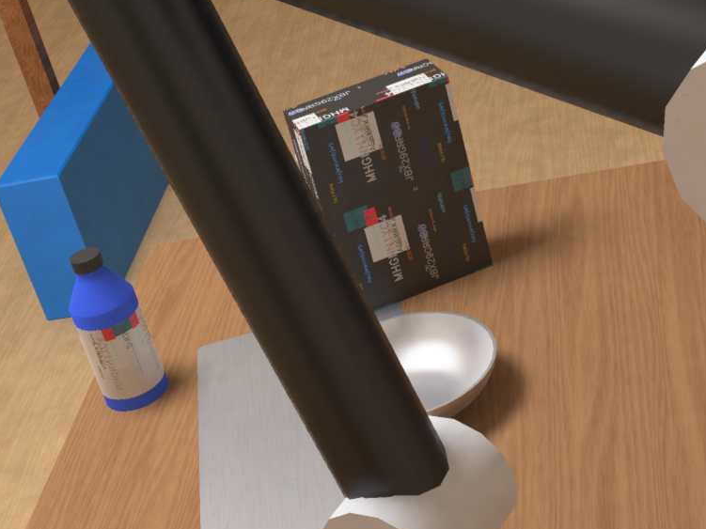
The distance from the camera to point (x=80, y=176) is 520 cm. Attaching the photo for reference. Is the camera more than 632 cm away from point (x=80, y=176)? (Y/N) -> N
